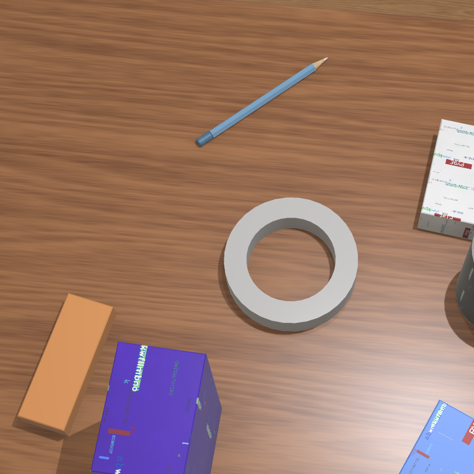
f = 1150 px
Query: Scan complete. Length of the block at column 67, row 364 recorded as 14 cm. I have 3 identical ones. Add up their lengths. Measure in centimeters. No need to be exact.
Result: 42 cm
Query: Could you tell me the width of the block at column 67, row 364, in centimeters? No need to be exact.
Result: 6 cm
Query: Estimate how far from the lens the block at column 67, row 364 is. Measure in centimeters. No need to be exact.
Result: 118 cm
